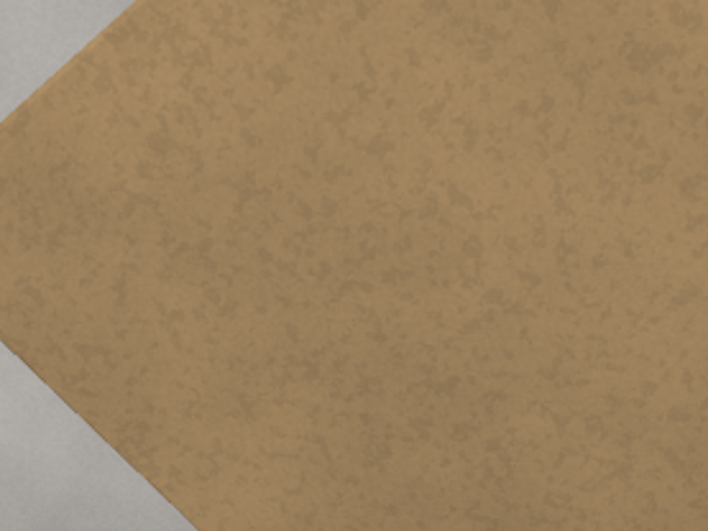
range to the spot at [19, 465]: 24.2 cm
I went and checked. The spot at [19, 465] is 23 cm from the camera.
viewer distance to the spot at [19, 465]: 23 cm
